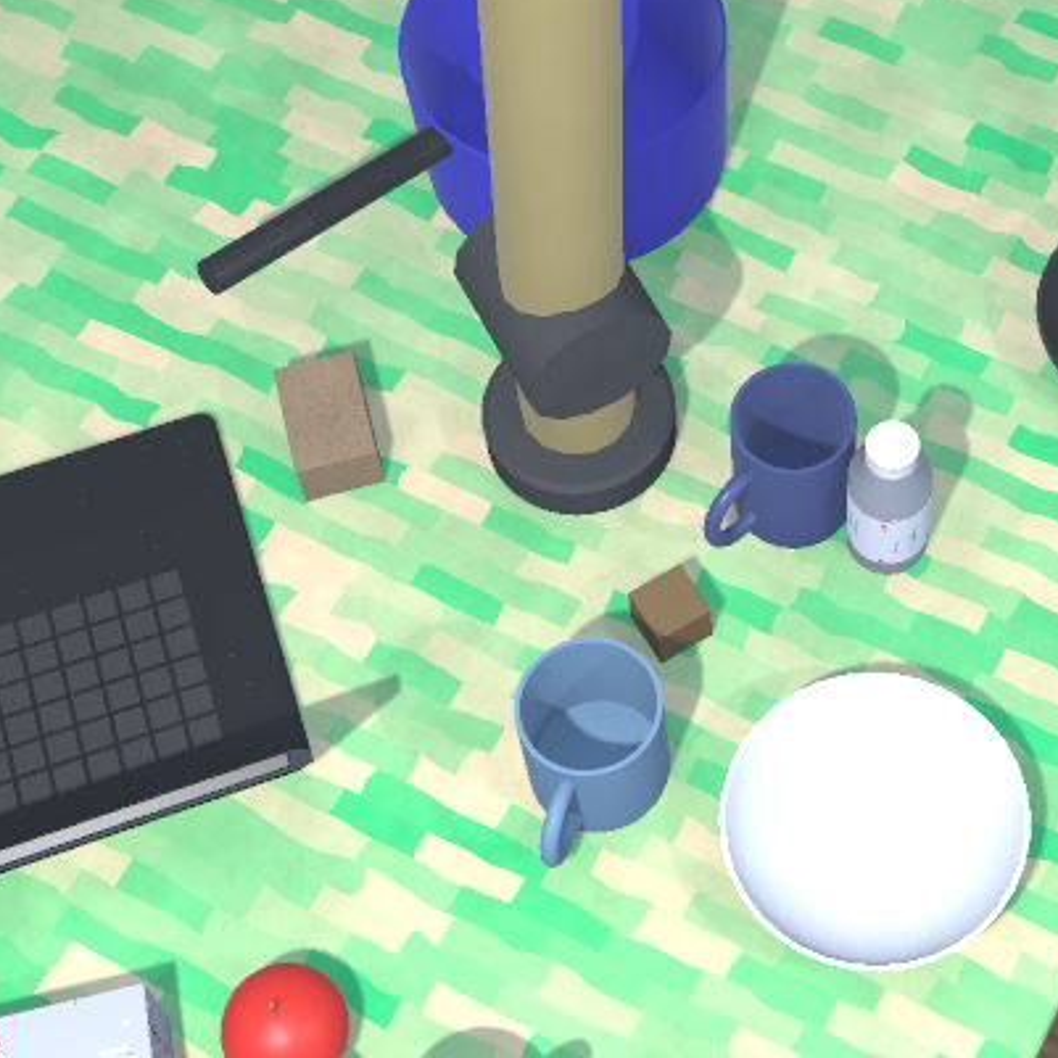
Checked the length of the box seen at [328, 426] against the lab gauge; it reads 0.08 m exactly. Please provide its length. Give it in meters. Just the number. 0.08
